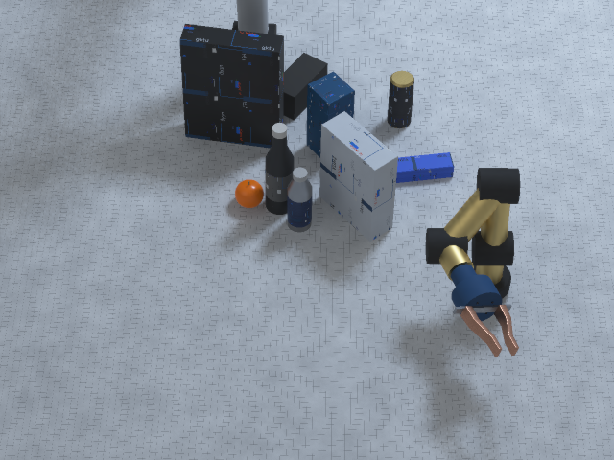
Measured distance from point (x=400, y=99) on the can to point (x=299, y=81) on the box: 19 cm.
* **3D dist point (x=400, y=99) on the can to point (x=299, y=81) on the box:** 19 cm
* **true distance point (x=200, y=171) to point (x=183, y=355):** 41 cm
